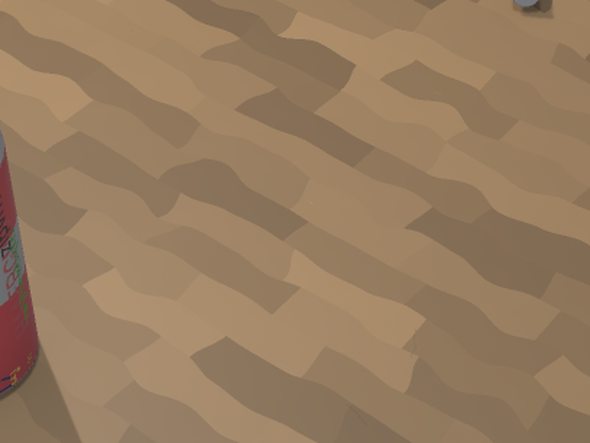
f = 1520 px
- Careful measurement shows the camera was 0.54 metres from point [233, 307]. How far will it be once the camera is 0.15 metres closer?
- 0.39 metres.
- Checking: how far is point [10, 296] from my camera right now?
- 0.485 metres.
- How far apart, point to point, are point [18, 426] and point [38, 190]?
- 0.113 metres.
